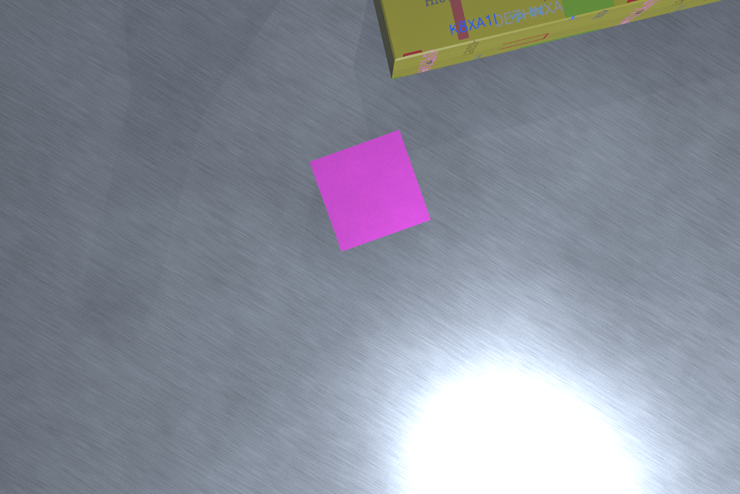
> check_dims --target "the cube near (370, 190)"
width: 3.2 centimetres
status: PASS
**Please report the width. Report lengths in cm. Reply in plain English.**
The physical width of the cube near (370, 190) comes out to 3.2 centimetres.

